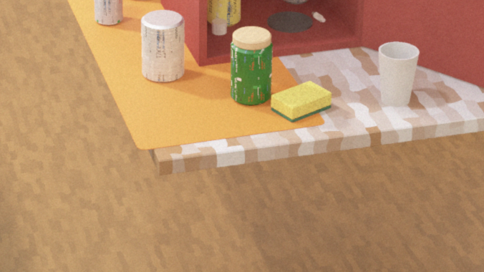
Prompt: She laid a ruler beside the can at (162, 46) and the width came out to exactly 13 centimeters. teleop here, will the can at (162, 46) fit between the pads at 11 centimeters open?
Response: nope

